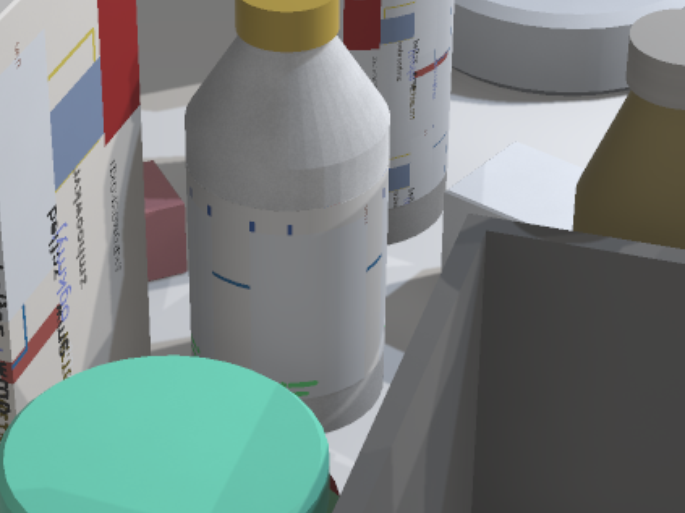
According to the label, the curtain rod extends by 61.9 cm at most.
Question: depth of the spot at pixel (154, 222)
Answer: Around 81.3 cm.

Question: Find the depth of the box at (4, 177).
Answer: Around 62.3 cm.

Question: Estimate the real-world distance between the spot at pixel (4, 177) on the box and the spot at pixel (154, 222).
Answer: Around 19.1 cm.

